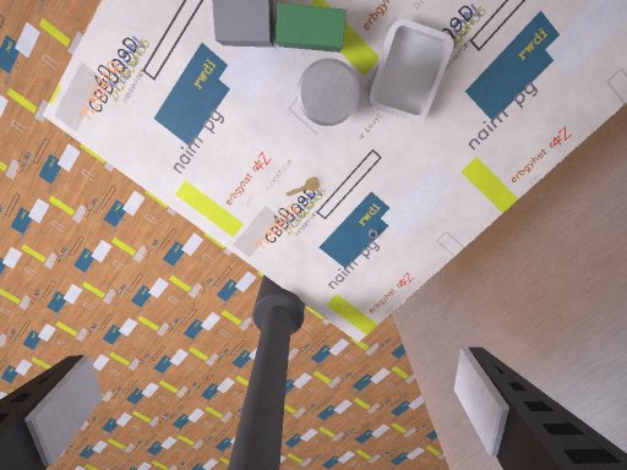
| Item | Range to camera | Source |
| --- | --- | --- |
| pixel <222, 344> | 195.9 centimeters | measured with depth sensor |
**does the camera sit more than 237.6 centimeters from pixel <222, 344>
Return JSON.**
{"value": false}

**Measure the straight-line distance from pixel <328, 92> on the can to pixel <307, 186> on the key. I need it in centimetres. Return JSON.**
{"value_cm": 19.8}

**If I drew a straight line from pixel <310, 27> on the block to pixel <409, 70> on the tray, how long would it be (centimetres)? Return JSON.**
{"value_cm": 16.3}

